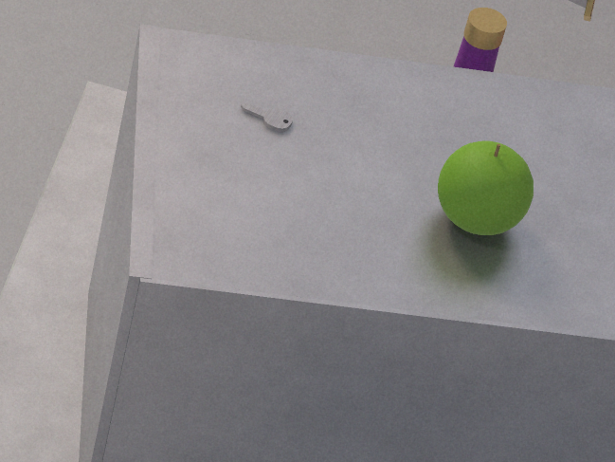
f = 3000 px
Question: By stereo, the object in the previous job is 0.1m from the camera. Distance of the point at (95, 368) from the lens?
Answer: 2.2m.

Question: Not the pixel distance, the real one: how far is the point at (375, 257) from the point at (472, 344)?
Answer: 0.1m.

